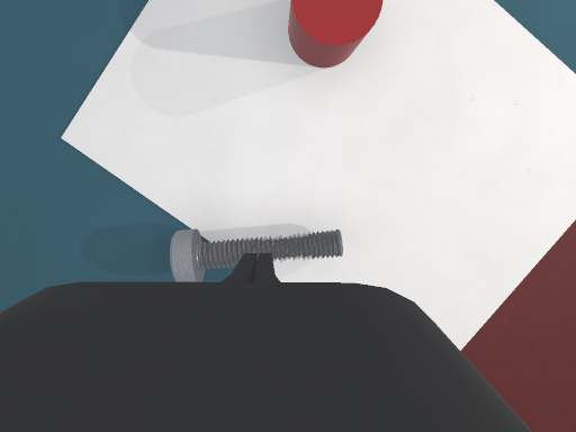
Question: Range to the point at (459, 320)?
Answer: 29 centimeters.

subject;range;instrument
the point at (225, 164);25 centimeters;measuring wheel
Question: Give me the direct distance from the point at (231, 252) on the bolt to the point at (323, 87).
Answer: 12 centimeters.

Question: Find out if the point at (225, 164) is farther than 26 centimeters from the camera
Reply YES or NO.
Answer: NO.

